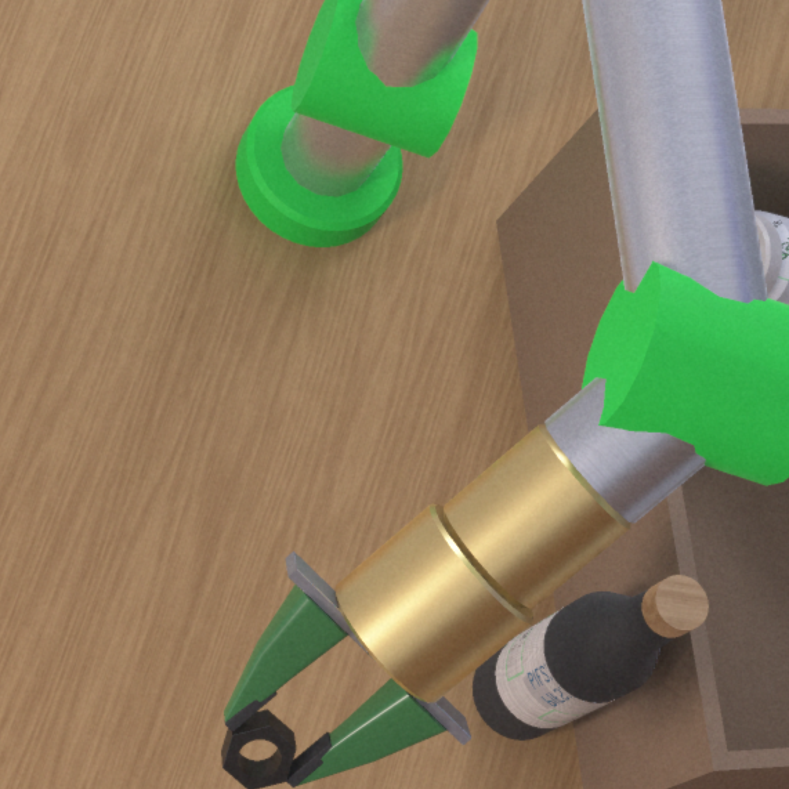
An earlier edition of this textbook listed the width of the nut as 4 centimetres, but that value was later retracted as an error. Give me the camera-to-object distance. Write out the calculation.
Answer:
Real size ≈ 3.5 cm
Endpoints: (235, 729), (288, 776)
Size in the image = √((288 - 235)² + (776 - 729)²) = 71 px
Focal length ≈ 2190 px
Distance = focal length × real size / size in the image = 2190 × 3.5 / 71 = 108.0 cm
